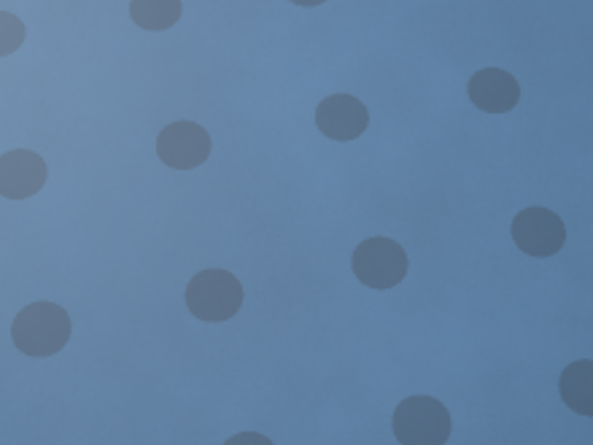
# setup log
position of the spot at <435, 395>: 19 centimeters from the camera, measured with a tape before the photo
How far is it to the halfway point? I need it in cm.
That comes to 9.5 centimeters.

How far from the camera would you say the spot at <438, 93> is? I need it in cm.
The camera is 21.9 centimeters from the spot at <438, 93>.

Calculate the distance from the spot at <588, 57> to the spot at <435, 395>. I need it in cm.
8.9 centimeters

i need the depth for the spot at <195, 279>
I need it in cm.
19.9 centimeters.

